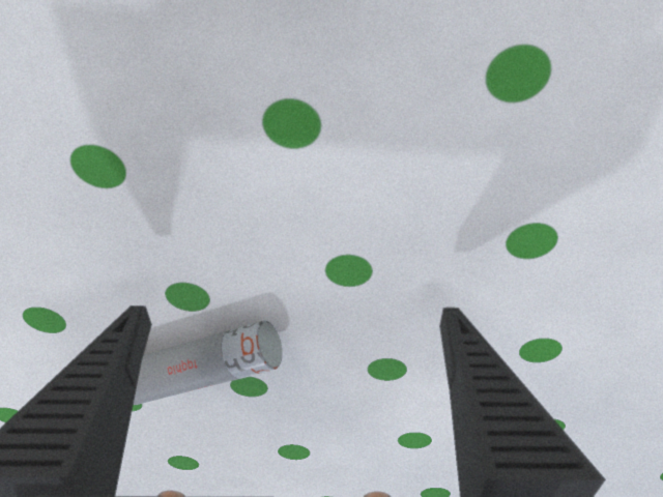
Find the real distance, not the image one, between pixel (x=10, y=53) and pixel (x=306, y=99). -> 5.9 centimeters
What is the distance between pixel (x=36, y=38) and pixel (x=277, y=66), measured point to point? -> 4.7 centimeters
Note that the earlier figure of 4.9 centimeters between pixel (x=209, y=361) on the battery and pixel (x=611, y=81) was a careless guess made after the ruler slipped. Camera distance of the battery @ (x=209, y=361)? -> 17.2 centimeters
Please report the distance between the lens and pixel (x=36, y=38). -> 11.9 centimeters
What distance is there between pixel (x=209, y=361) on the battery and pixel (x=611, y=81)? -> 12.3 centimeters
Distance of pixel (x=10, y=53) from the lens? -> 12.1 centimeters
